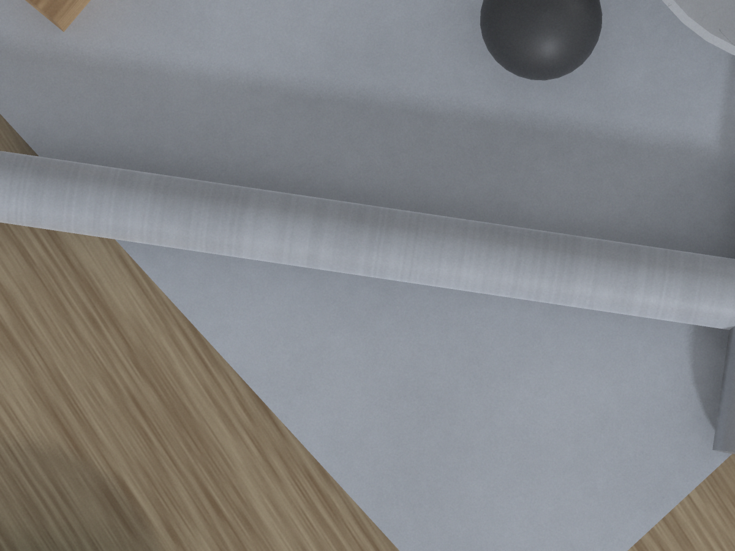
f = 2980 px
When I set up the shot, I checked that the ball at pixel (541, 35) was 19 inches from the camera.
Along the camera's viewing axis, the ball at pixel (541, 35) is 19 inches out.
